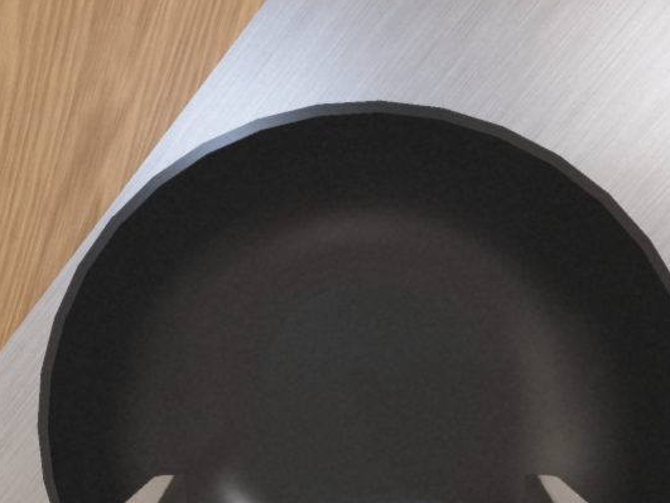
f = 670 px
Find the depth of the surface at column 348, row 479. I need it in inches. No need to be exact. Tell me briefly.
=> 9 inches from the camera.
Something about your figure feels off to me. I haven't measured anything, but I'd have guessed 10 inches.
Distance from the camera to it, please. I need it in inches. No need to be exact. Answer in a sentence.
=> That's 9 inches.
